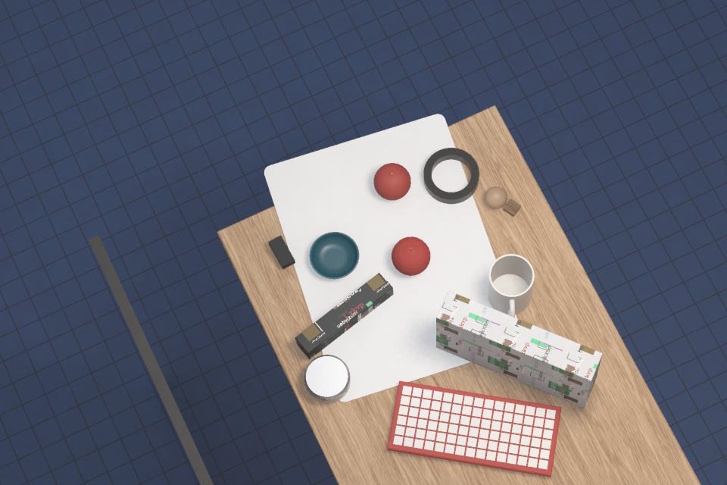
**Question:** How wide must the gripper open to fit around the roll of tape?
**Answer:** 0.1 m

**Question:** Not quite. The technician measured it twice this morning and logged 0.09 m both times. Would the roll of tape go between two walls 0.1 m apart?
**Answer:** yep

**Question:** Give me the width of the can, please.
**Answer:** 0.07 m

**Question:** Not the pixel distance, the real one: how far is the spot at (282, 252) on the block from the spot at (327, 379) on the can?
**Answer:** 0.23 m

